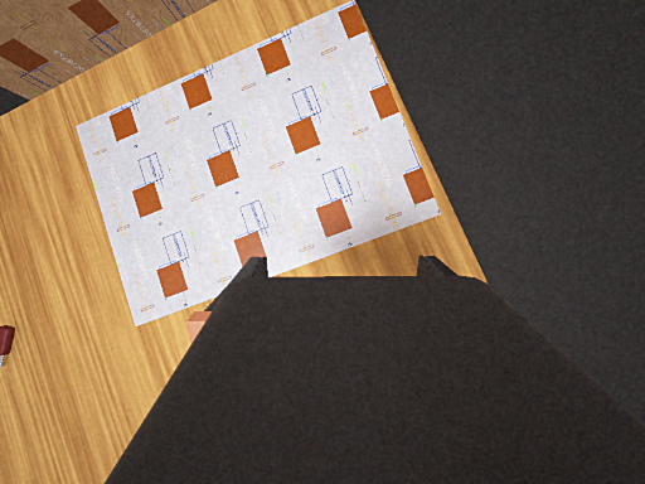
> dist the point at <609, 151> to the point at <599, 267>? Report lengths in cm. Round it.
Around 35cm.
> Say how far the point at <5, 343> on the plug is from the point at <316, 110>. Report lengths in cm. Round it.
My estimate is 37cm.
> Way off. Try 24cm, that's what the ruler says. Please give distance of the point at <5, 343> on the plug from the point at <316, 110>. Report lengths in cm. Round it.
Straight line: 24cm.
